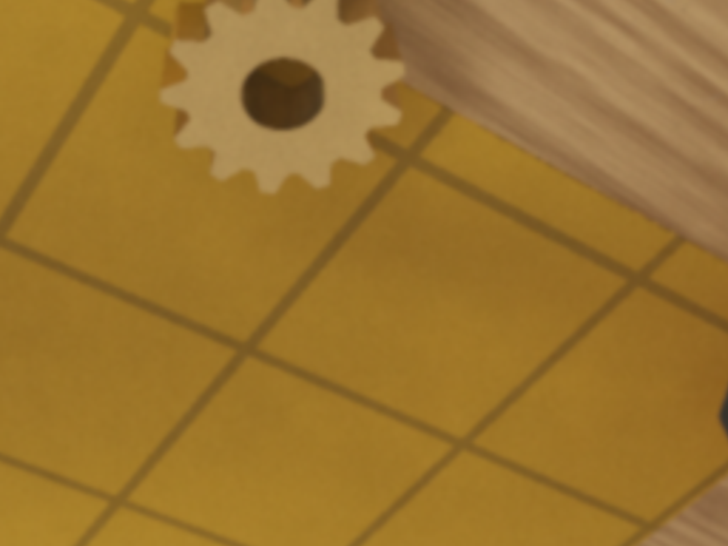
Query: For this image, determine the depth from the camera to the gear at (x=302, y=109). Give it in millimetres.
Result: 155
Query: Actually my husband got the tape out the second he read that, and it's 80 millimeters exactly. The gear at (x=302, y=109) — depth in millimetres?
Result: 80
